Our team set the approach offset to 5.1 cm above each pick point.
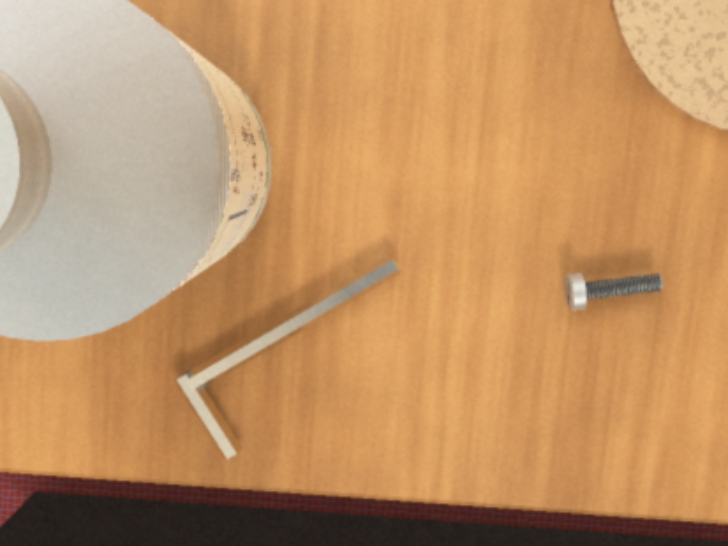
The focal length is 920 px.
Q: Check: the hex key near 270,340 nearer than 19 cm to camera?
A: no
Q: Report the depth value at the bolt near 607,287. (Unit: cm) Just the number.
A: 28
